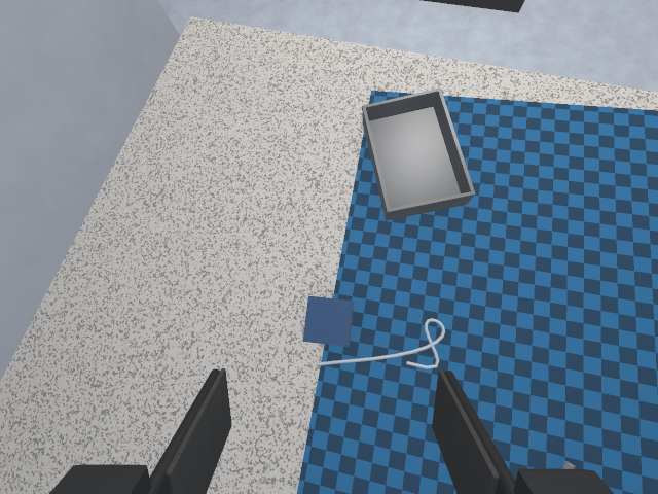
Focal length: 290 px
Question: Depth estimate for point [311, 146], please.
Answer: About 39.7 centimetres.

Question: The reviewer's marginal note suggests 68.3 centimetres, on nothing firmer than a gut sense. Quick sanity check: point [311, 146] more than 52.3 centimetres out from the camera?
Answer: No.

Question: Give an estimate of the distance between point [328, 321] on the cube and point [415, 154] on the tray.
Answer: About 23.3 centimetres.

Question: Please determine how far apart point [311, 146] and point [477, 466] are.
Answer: About 38.6 centimetres.

